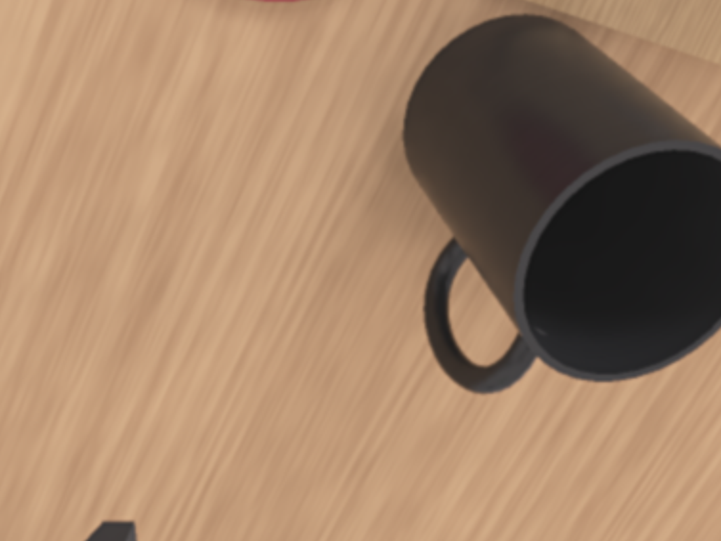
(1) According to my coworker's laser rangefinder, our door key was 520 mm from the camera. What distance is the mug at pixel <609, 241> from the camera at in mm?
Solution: It's about 414 mm away.
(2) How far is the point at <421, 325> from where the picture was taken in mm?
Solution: The point at <421, 325> sits about 473 mm away.
